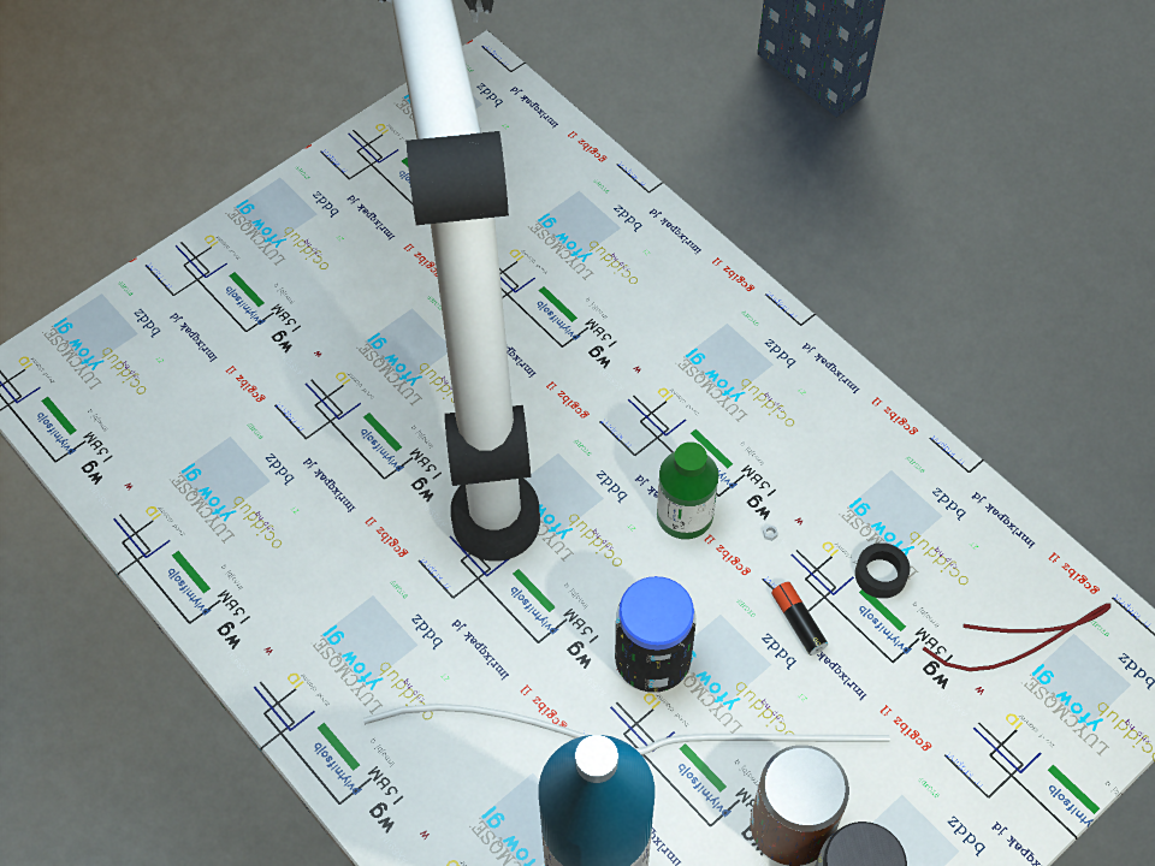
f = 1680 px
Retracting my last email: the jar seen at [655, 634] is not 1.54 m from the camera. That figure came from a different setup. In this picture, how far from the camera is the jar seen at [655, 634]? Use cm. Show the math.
Physical span ≈ 6.7 cm
Edges: (616, 632), (693, 636)
Span in the image = √((693 − 616)² + (636 − 632)²) = 77 px
Distance = focal length × physical span ÷ span in the image = 1680 × 6.7 ÷ 77 = 146.2 cm
